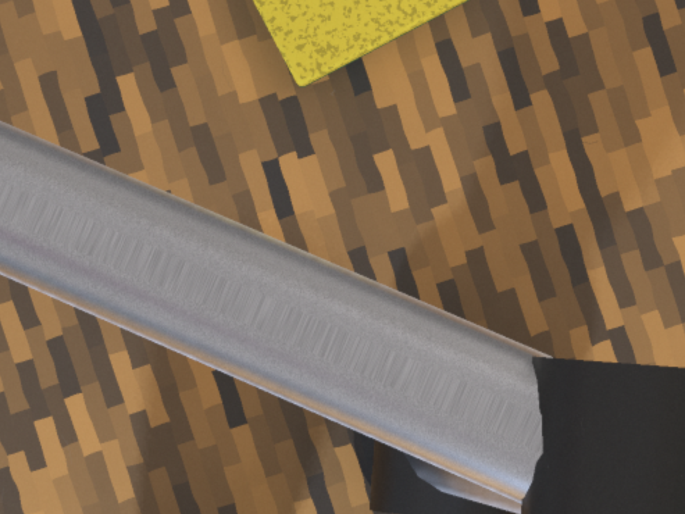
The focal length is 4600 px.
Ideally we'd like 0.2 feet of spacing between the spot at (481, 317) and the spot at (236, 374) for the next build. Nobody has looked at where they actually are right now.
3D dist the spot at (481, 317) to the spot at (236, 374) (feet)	1.7
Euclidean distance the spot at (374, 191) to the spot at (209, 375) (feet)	0.4
